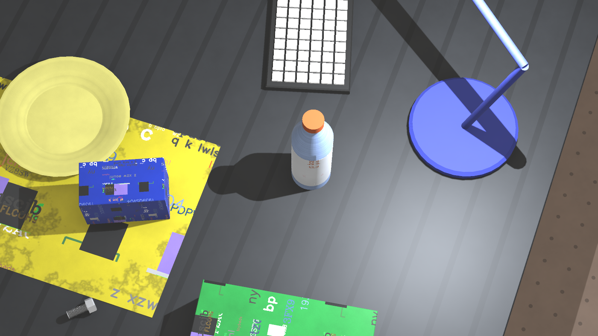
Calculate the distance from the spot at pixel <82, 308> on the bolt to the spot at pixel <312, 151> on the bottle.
About 0.39 metres.
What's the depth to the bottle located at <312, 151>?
About 1.6 metres.
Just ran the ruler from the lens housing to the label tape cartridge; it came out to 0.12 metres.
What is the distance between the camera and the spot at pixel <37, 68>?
About 1.78 metres.
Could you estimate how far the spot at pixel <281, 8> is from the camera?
About 1.83 metres.
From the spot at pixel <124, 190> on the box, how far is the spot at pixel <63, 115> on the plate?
About 0.2 metres.
